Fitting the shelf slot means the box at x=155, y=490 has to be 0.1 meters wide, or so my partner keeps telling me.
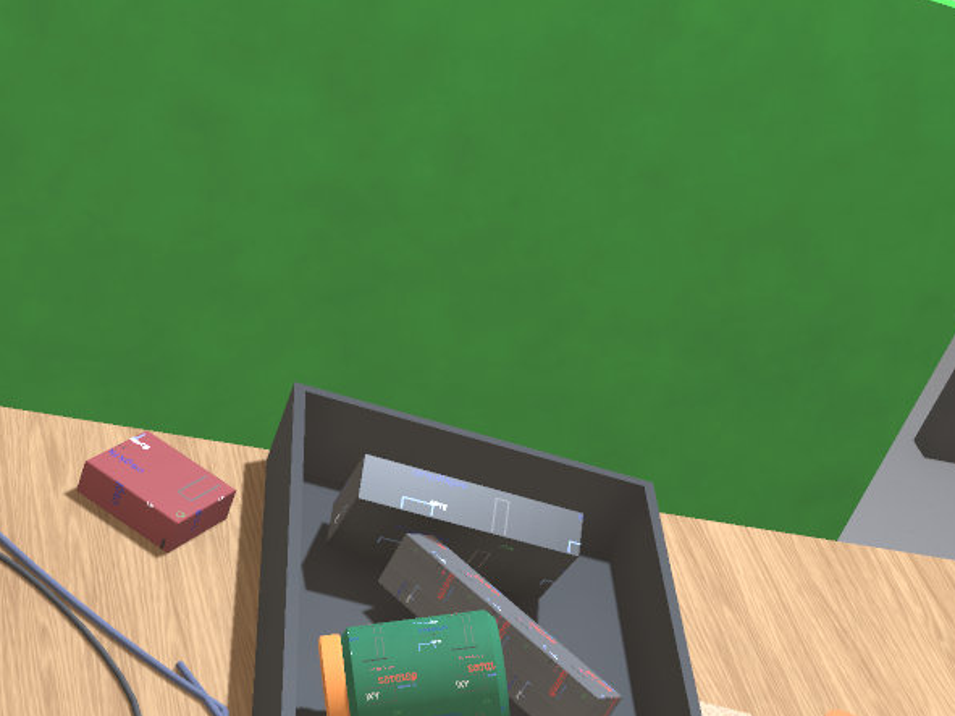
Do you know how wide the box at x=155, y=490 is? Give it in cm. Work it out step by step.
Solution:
Depth ~ 144.0 cm
Edges: (101, 453), (210, 527)
Apparent span = sqrt((210 - 101)**2 + (527 - 453)**2) = 132 px
Focal length ~ 1990 px
Actual span = depth * apparent span / focal length = 144.0 * 132 / 1990 = 9.6 cm
